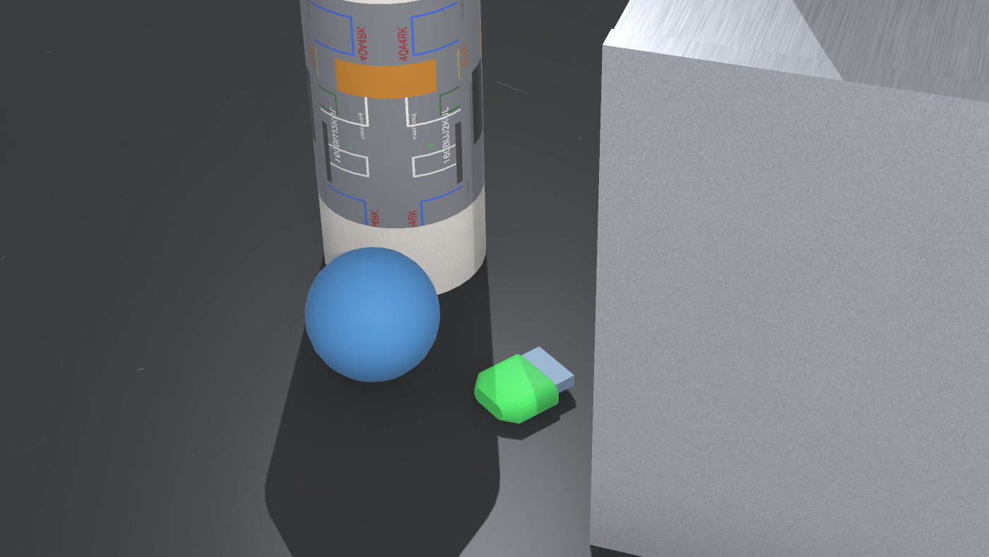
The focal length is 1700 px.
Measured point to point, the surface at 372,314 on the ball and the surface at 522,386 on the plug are 70 mm apart.
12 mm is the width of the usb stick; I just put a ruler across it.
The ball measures 55 mm across.
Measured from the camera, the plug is 703 mm away.
